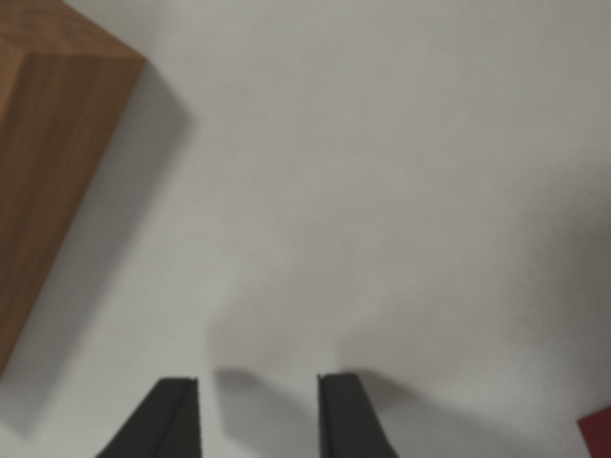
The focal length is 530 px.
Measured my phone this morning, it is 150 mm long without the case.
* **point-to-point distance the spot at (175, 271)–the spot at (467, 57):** 80 mm.
